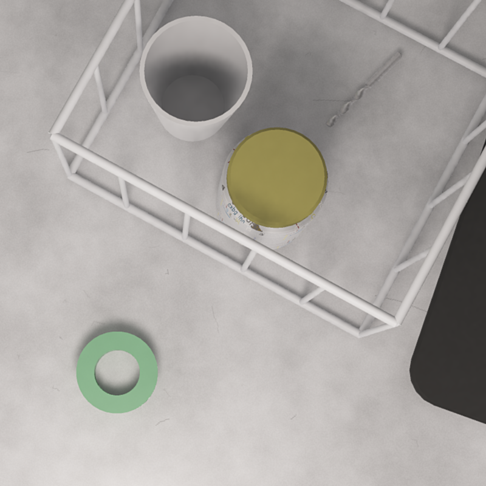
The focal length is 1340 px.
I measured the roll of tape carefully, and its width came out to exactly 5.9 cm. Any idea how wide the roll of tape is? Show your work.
Actual span = 5.9 cm (your figure)
Answer: 5.9 cm
